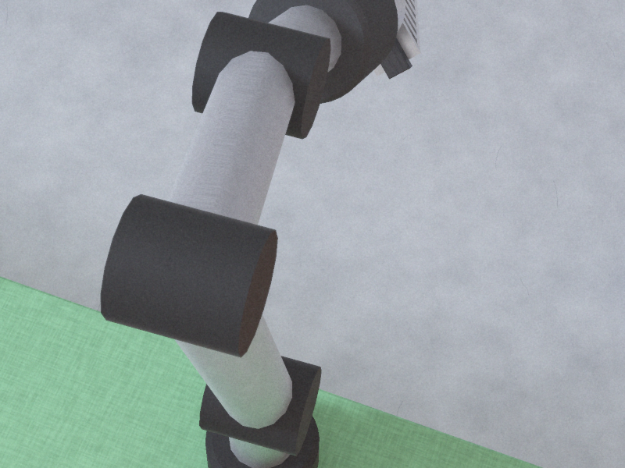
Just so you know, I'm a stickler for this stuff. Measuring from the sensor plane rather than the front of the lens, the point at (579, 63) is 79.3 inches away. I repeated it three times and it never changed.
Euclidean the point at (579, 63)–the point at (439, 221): 11.1 inches.
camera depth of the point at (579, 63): 79.3 inches.
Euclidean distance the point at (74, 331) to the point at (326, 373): 29.5 inches.
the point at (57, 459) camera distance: 40.9 inches.
